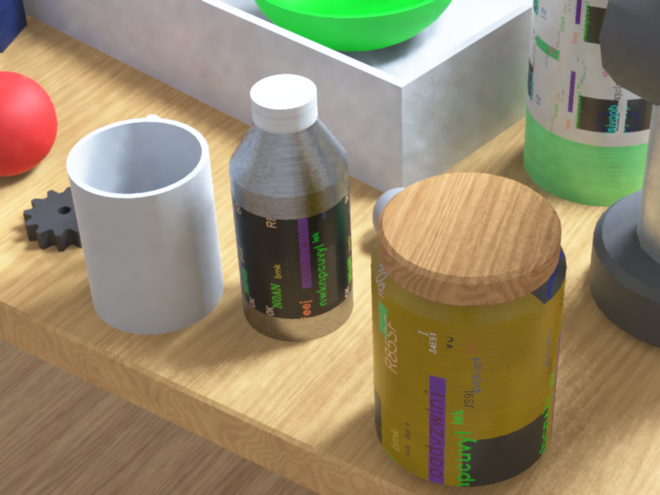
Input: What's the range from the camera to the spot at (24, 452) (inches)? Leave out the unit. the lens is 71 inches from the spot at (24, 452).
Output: 71
